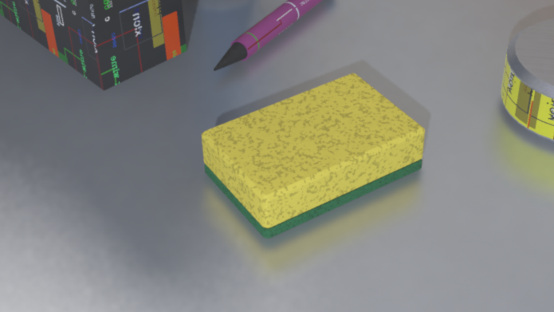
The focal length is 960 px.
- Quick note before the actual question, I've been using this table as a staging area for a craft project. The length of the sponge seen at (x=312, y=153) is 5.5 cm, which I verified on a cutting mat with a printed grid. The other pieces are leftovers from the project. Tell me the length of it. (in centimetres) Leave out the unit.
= 5.5
